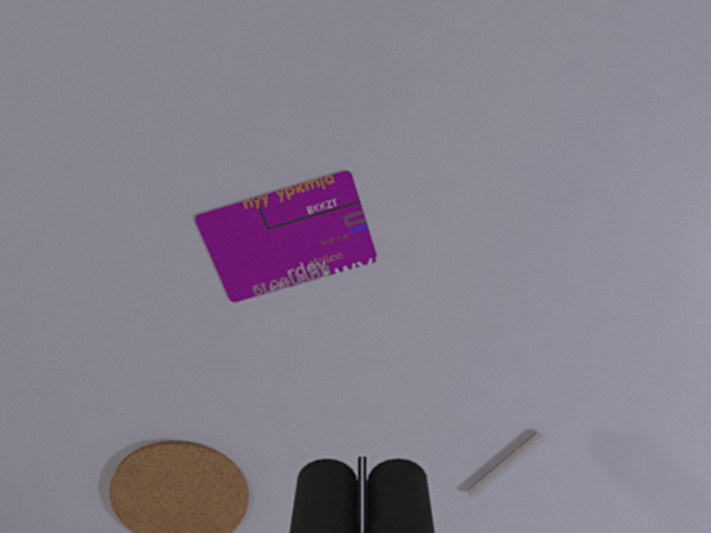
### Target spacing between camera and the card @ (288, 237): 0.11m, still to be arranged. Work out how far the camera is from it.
0.316m

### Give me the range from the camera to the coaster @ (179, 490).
0.379m

